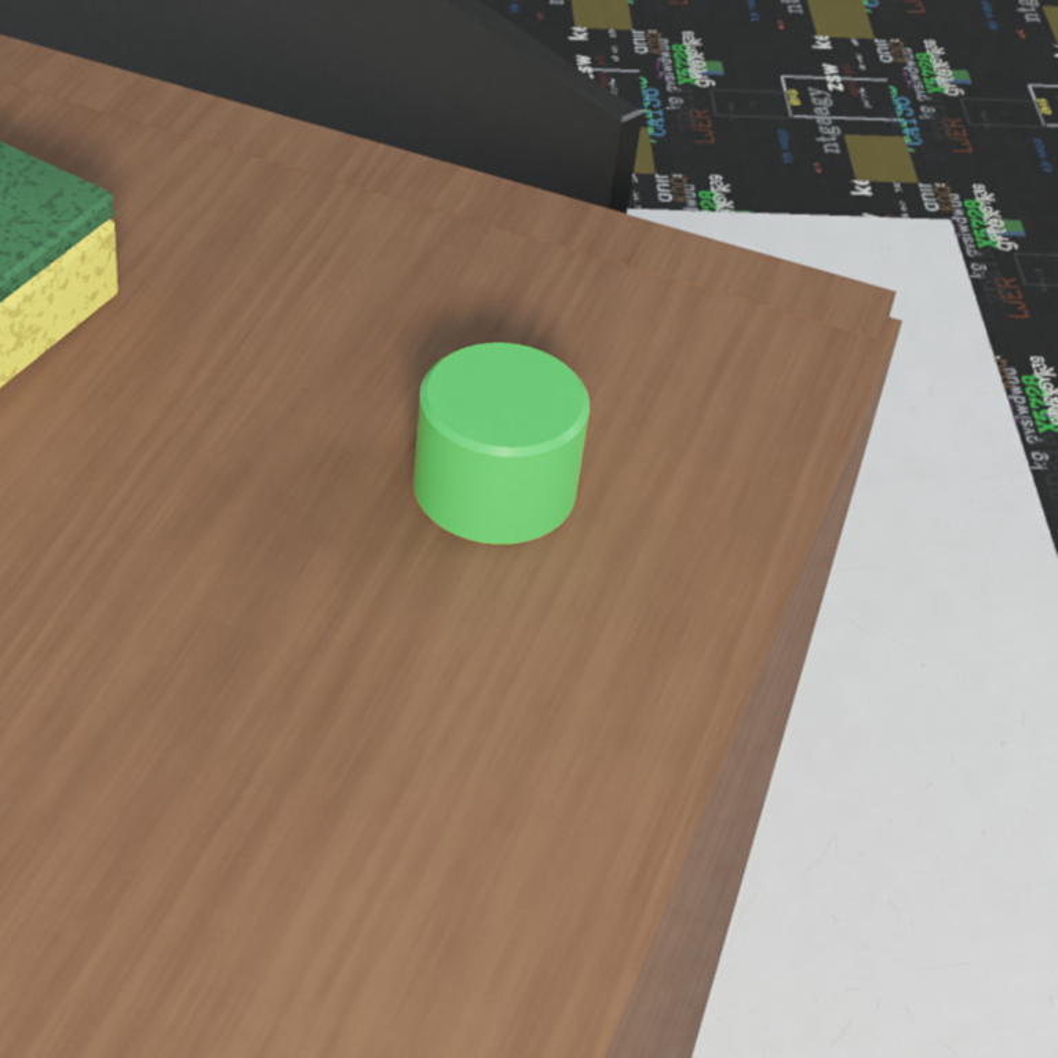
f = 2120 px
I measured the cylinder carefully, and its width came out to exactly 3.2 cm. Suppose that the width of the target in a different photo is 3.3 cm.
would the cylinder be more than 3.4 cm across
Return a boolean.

false

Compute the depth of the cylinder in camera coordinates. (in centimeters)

~40.8 cm

